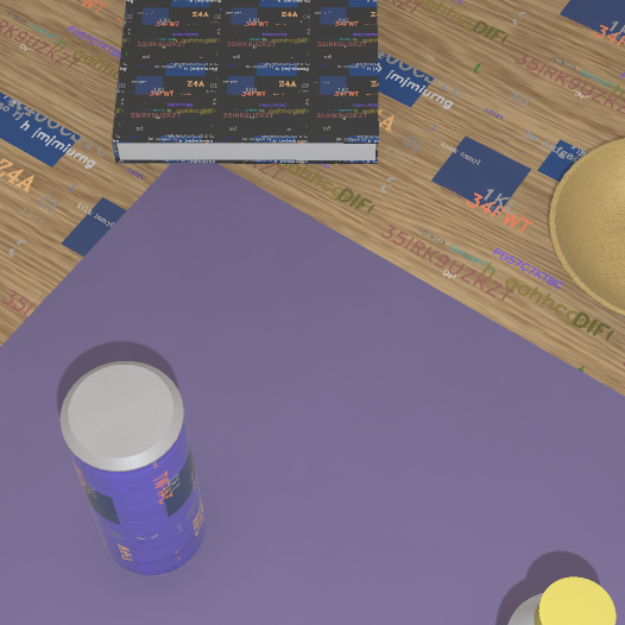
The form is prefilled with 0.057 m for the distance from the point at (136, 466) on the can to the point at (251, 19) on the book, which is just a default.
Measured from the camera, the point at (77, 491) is 0.689 m away.
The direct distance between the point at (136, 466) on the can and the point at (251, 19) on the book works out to 0.374 m.
